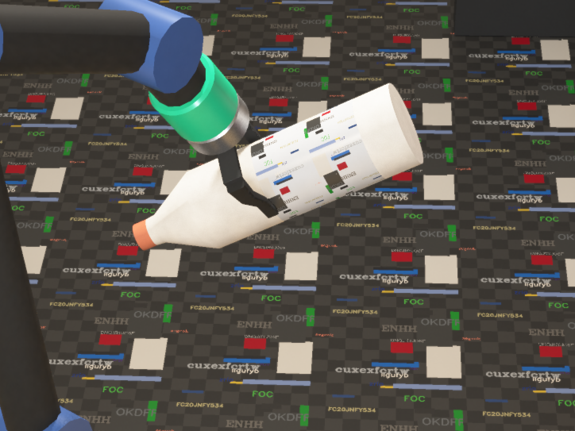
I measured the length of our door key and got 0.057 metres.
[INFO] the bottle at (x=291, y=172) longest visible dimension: 0.3 metres.
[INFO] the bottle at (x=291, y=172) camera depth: 1.7 metres.
